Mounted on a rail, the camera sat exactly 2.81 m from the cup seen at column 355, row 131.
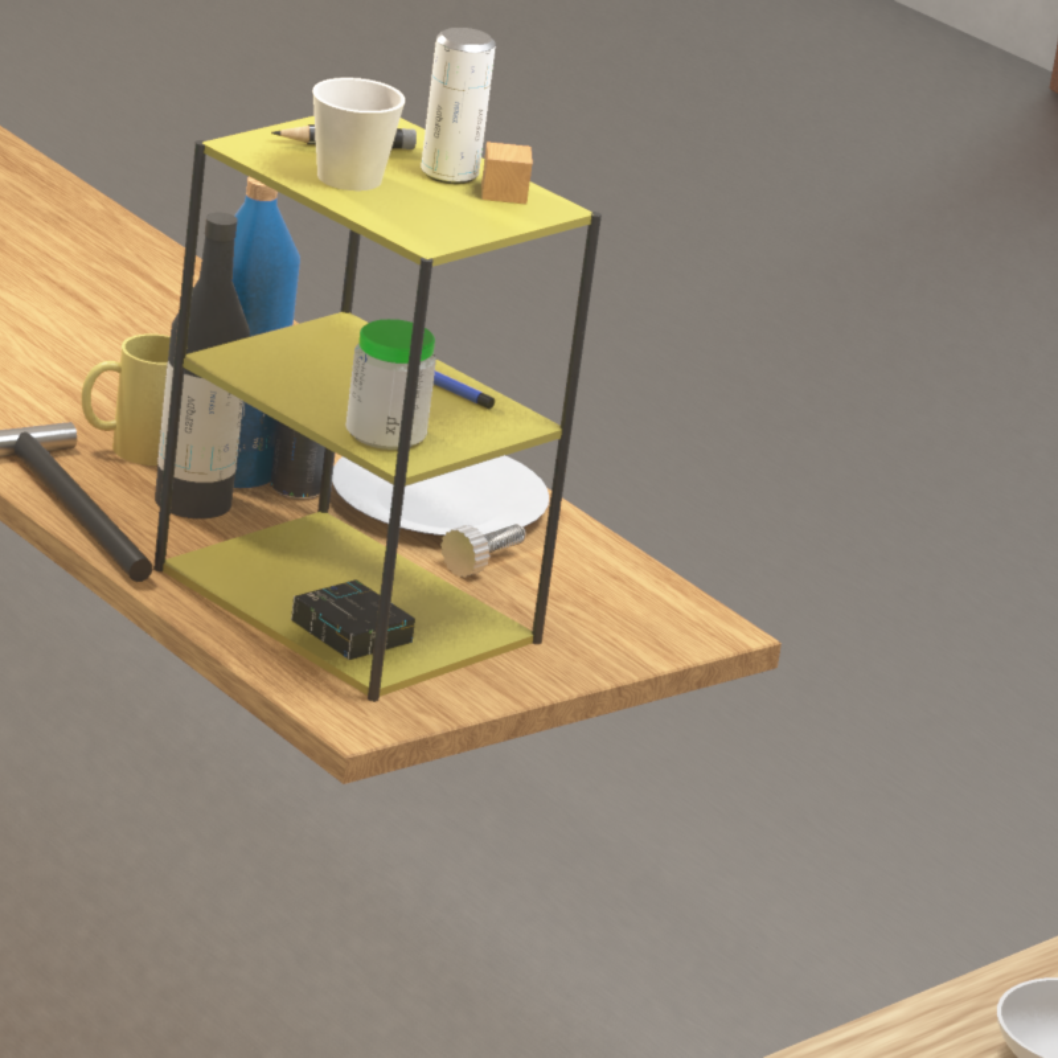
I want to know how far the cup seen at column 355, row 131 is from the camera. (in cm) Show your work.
Depth ~ 281.0 cm (given)
Answer: 281.0 cm
